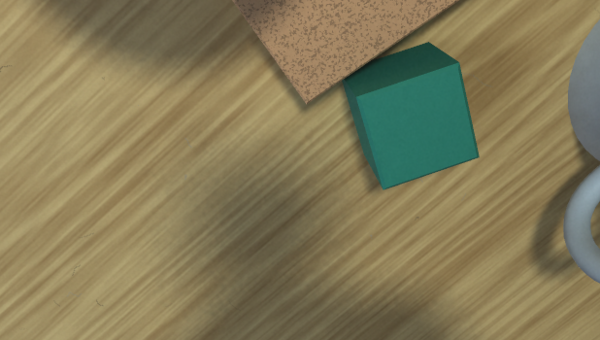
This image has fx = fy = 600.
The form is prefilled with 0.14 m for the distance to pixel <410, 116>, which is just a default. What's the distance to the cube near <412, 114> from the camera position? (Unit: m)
0.197 m
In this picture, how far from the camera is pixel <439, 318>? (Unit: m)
0.278 m
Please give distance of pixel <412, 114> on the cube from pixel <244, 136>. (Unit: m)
0.069 m
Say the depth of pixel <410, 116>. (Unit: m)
0.198 m
